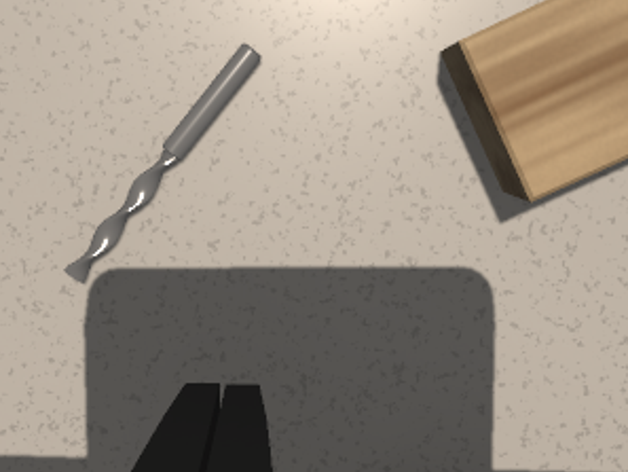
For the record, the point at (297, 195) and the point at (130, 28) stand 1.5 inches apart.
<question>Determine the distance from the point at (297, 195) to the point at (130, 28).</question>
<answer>1.5 inches</answer>
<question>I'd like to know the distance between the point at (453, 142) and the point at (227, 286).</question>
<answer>1.7 inches</answer>
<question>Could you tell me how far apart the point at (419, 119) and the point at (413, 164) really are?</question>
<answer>0.3 inches</answer>
